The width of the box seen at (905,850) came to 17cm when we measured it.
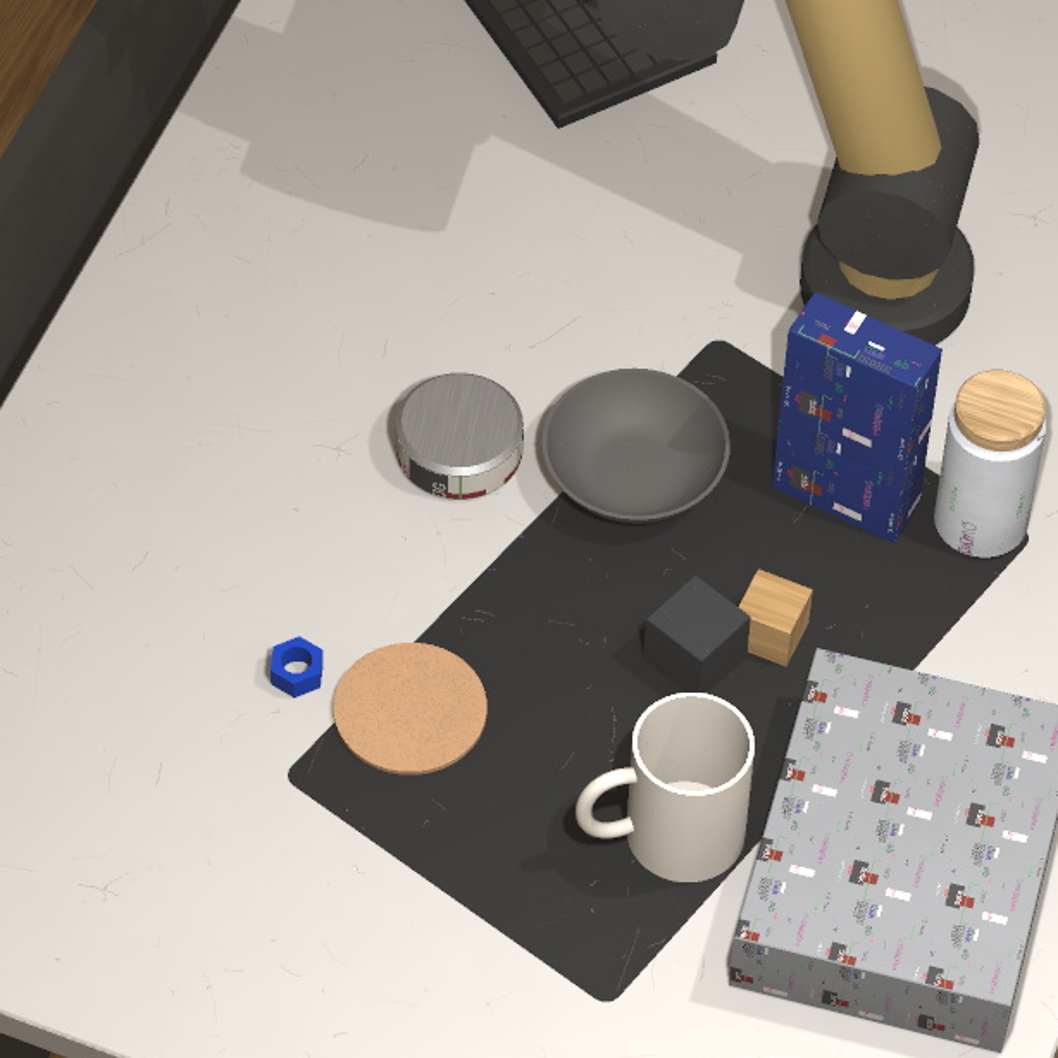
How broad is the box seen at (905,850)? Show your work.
Actual size = 17.0 cm (given)
Answer: 17.0 cm
